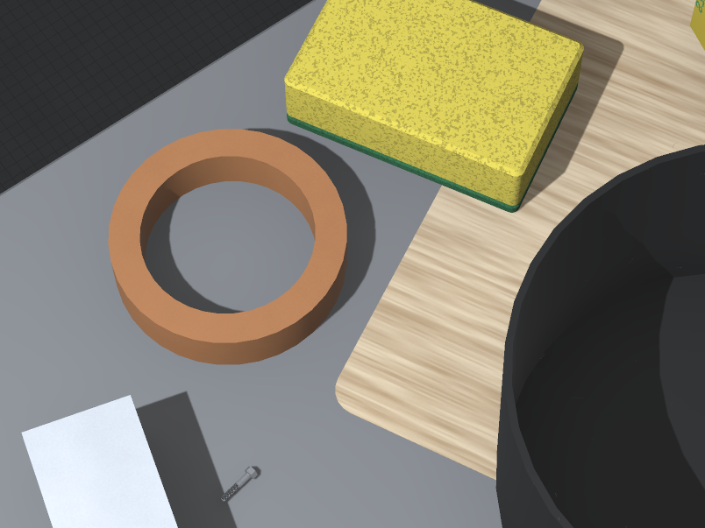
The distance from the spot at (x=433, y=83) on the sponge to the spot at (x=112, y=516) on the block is 24 cm.
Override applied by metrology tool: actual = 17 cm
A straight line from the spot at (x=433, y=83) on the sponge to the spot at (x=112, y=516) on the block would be 17 cm long.
